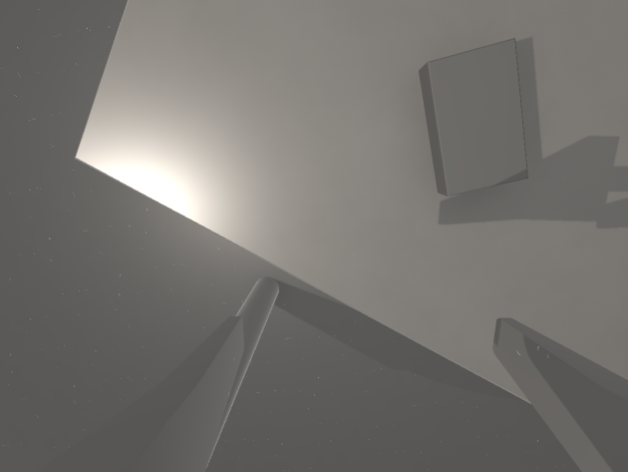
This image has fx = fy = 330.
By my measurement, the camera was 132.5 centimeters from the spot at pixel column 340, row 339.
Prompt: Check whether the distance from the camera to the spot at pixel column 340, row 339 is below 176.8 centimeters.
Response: yes

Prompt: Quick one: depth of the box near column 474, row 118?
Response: Depth: 21.4 centimeters.

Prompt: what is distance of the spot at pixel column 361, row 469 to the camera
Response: That's 147.7 centimeters.

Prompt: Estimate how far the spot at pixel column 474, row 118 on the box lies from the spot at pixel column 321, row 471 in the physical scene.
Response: I get 172.6 centimeters.

